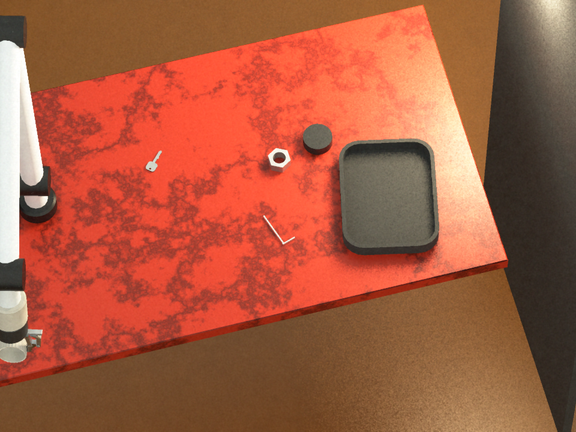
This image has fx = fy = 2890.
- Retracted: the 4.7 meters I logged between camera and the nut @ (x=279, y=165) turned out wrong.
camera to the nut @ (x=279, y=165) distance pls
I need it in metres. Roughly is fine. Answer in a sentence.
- Seen from the camera, the nut @ (x=279, y=165) lies at a depth of 5.5 meters.
